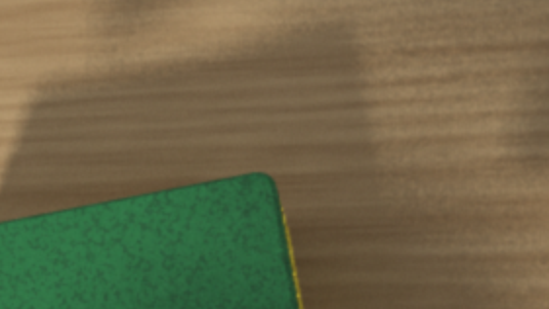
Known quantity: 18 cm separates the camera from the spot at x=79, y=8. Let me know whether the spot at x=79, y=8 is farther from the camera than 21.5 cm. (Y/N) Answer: N.
